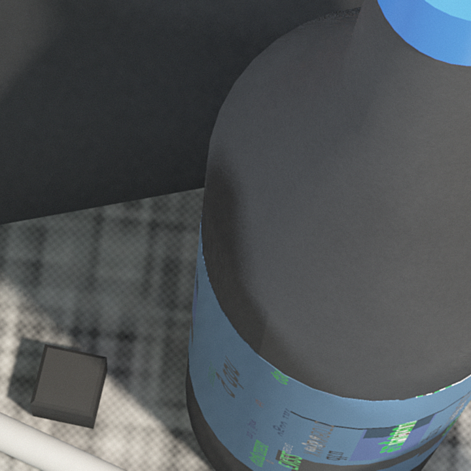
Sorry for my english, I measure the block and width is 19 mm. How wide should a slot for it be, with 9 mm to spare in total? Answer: That would be 28 mm.
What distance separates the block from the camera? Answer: 590 mm.
